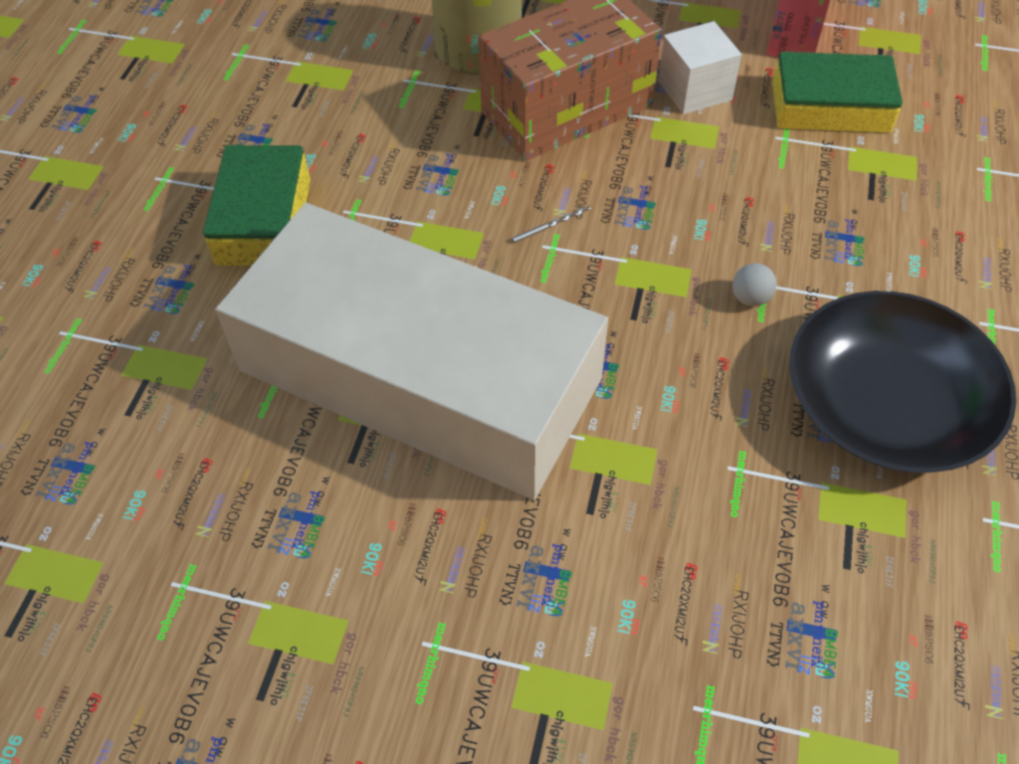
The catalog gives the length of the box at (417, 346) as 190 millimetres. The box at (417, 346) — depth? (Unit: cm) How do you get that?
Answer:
Physical size: about 19.0 cm (given)
Endpoints: (250, 267), (581, 413)
Size in pixels = sqrt((581 - 250)^2 + (413 - 267)^2) = 362 px
Focal length: about 1020 px
Distance = focal length * physical size / size in pixels = 1020 * 19.0 / 362 = 53.5 cm
